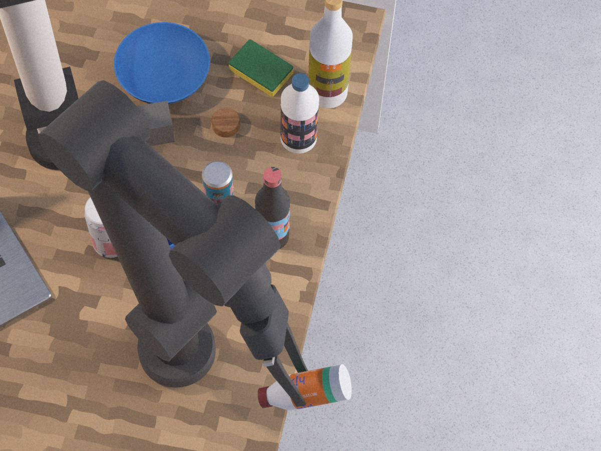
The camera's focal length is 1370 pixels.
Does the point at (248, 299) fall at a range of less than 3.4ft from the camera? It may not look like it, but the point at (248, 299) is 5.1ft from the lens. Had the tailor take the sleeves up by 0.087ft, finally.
No.
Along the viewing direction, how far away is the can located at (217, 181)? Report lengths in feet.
Approx. 6.6ft.
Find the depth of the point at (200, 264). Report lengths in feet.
Approx. 4.9ft.
